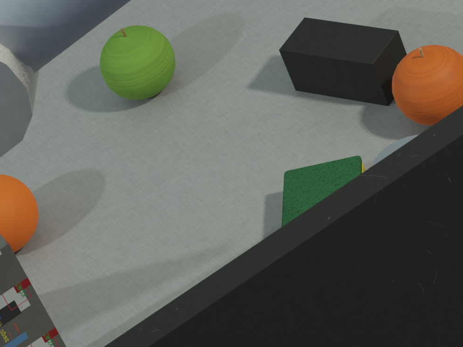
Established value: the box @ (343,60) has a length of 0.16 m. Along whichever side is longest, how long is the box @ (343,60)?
0.16 m
